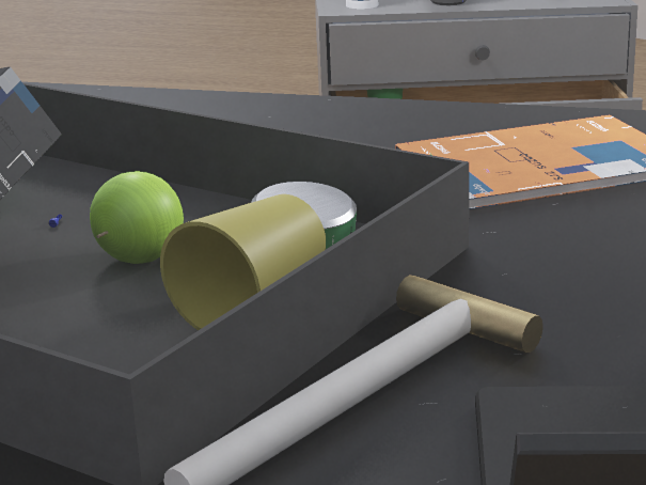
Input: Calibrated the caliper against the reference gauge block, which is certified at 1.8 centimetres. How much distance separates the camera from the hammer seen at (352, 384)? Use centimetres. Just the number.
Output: 76.1
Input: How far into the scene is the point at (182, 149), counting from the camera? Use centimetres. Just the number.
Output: 113.8
